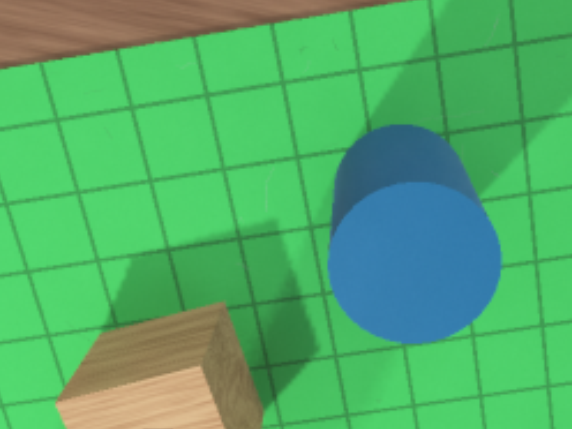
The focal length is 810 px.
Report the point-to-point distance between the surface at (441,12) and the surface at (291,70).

Looks like 2 inches.

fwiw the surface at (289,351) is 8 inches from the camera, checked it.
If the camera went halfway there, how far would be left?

That would be 4 inches.

